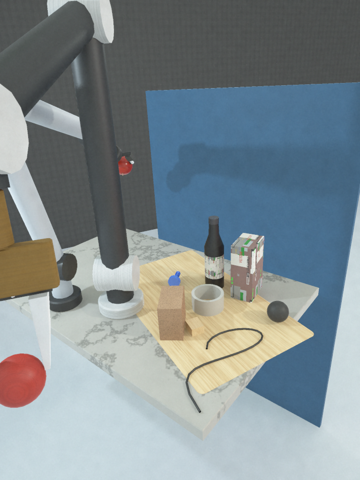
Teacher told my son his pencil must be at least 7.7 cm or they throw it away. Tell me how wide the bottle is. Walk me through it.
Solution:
Distance: about 104.0 cm
Edge pixels: (204, 251), (223, 251)
Size in pixels = 223 - 204 = 19 px
Focal length: about 350 px
Actual size = distance * size in pixels / focal length = 104.0 * 19 / 350 = 5.6 cm
